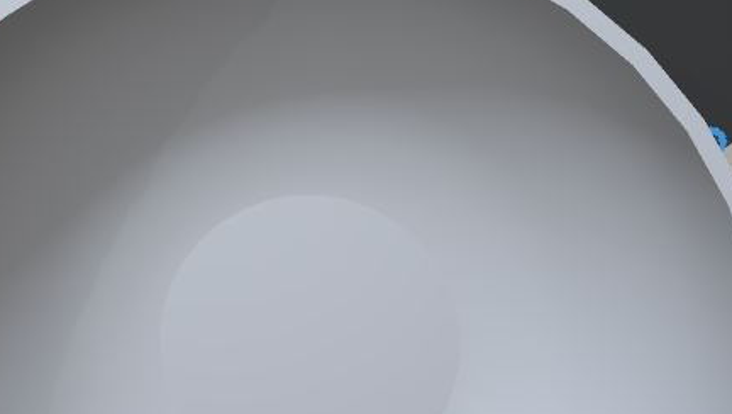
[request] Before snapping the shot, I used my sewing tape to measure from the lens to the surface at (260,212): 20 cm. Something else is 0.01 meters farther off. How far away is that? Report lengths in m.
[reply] 0.21
